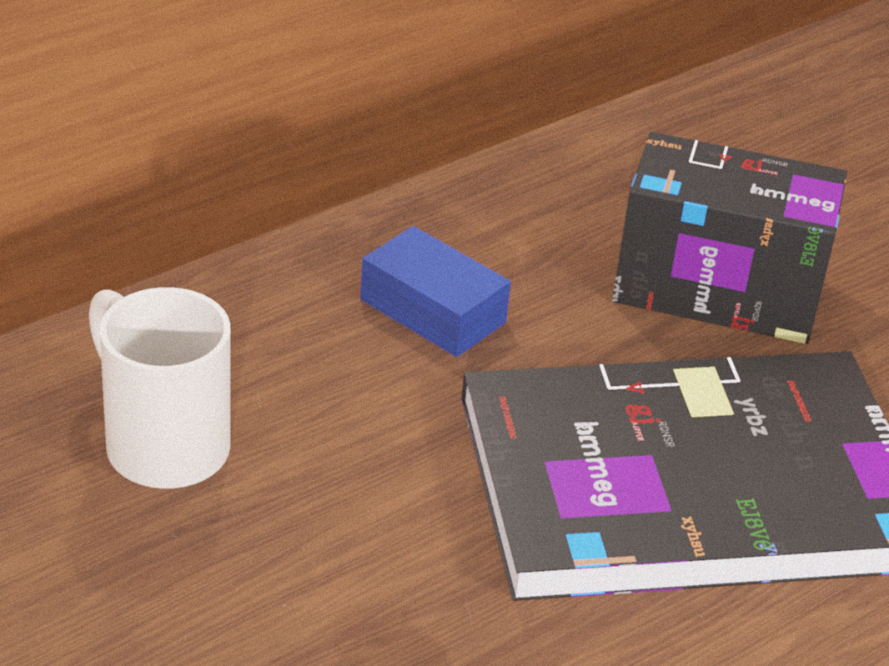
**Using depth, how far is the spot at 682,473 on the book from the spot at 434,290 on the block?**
18.4 centimeters.

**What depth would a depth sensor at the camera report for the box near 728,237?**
111.1 centimeters.

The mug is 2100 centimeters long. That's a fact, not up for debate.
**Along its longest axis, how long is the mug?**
I think there's been a mix-up: it looks like 10.4 centimeters, not 2100 centimeters.

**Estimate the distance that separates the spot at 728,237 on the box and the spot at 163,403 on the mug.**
34.2 centimeters.

